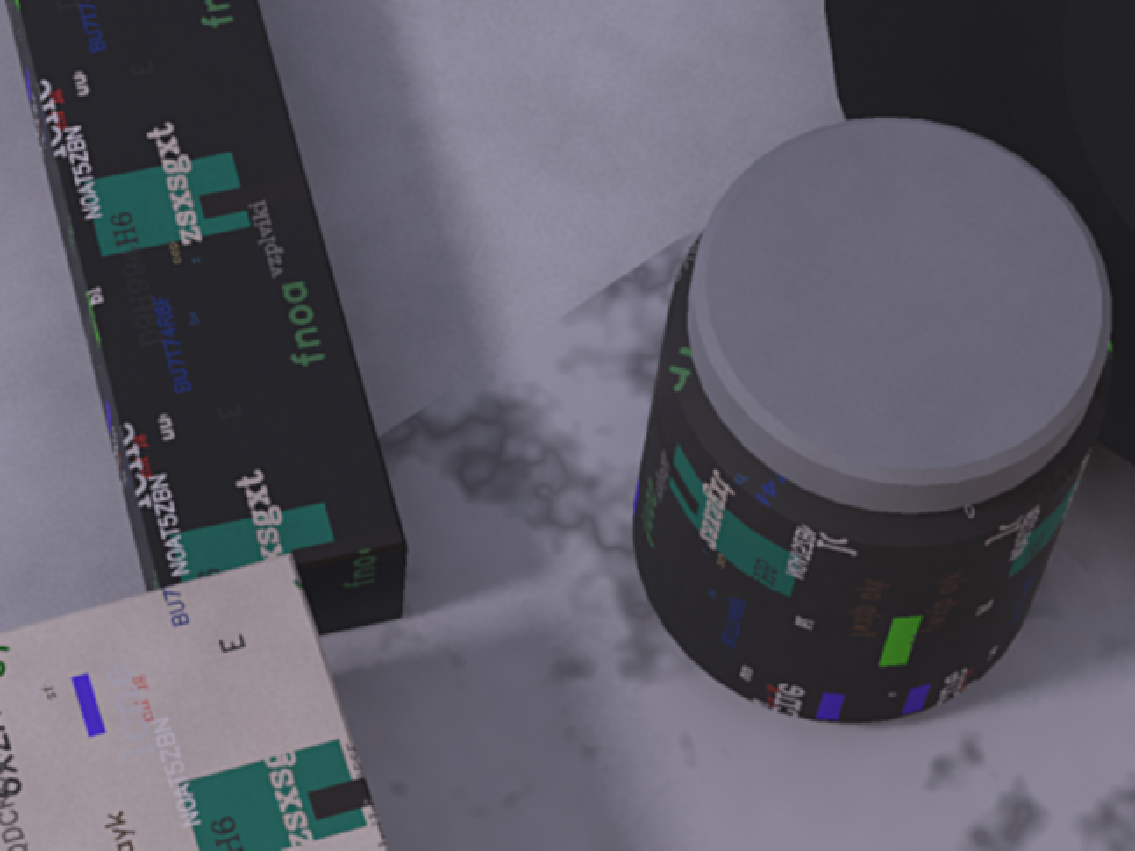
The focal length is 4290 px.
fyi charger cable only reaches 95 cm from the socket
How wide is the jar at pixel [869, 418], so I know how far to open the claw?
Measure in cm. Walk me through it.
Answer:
Depth ≈ 74.4 cm
Endpoints: (663, 341), (1070, 498)
Span in pixels = √((1070 − 663)² + (498 − 341)²) = 436 px
True span = depth × span in pixels / focal length = 74.4 × 436 / 4290 = 7.6 cm
